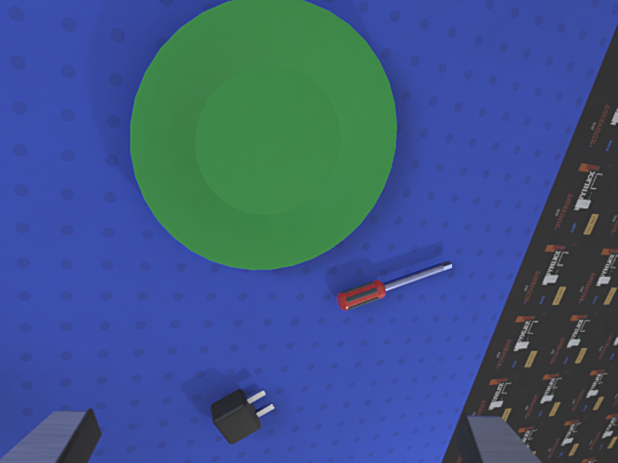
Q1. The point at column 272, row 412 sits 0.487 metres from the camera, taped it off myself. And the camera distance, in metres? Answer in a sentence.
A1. The camera sees the point at column 272, row 412 at a depth of 0.487 metres.

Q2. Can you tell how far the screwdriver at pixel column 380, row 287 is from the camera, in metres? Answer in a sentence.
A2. The depth at the screwdriver at pixel column 380, row 287 is 0.445 metres.

